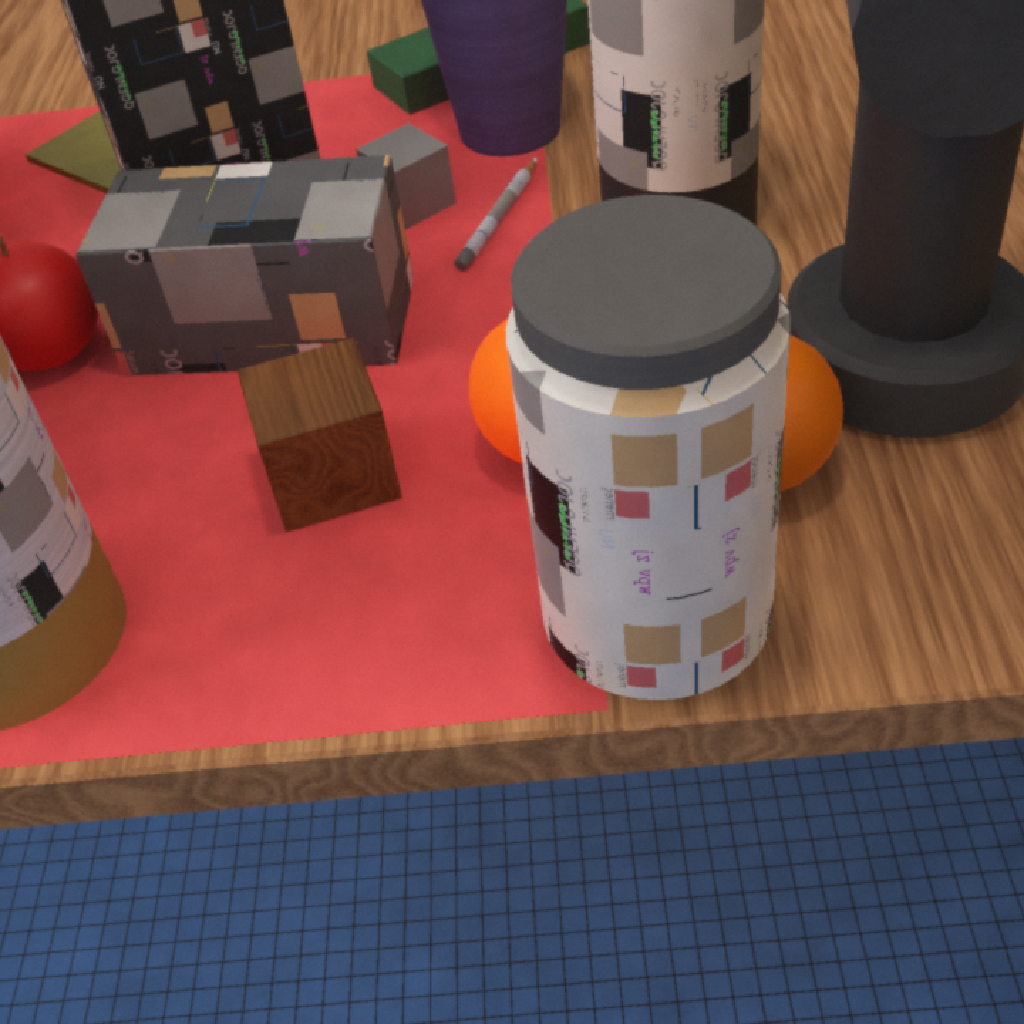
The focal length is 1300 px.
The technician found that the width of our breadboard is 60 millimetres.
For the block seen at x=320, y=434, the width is 48 millimetres.
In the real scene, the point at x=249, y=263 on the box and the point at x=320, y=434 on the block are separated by 105 millimetres, point to point.
